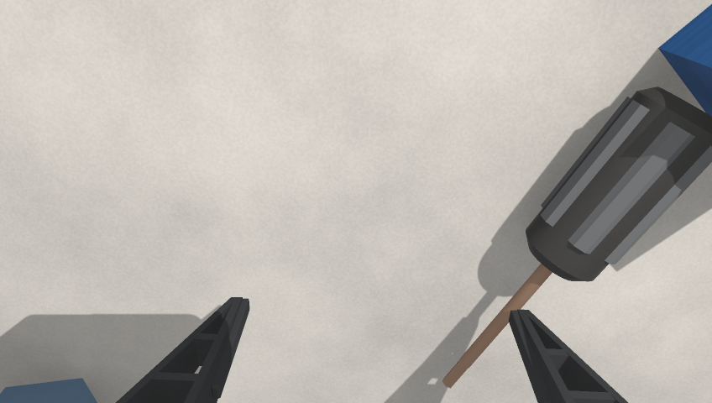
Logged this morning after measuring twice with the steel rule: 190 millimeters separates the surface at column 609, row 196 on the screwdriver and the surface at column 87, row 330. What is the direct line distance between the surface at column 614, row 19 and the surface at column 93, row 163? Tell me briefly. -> 161 millimeters
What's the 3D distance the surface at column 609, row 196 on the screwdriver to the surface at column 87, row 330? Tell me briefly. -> Straight line: 190 millimeters.
